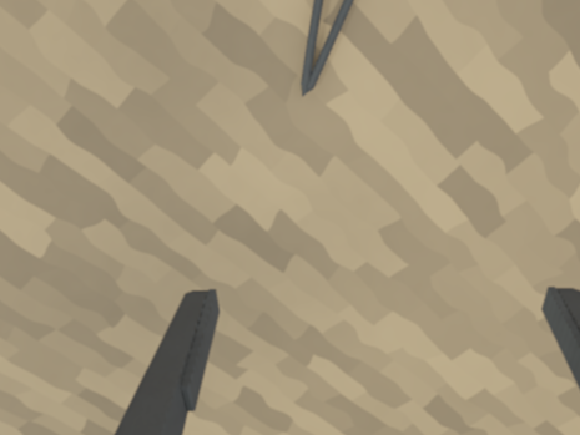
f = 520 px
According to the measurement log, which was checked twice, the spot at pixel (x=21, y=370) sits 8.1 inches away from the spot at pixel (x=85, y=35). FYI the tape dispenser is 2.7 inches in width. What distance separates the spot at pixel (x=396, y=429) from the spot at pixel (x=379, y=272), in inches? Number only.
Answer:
5.1
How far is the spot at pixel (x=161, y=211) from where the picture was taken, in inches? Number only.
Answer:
10.3
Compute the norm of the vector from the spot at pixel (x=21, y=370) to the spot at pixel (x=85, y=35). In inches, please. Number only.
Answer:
8.1
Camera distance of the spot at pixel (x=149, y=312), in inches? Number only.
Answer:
11.6
